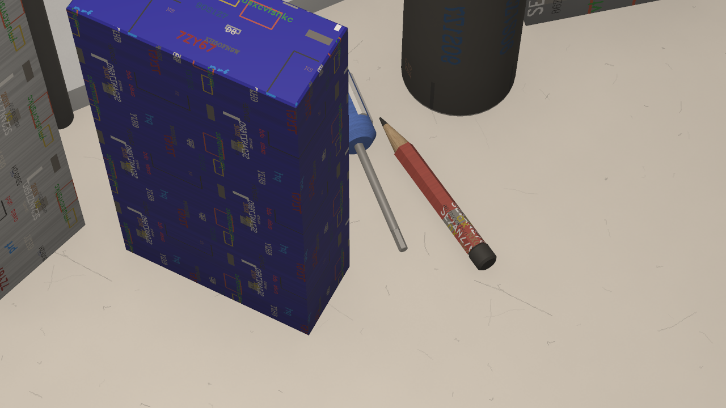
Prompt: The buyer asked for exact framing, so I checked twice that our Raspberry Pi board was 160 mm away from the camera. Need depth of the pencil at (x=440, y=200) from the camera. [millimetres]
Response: The depth is 720 millimetres.

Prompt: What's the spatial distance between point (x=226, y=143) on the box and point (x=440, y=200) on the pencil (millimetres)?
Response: My estimate is 155 millimetres.

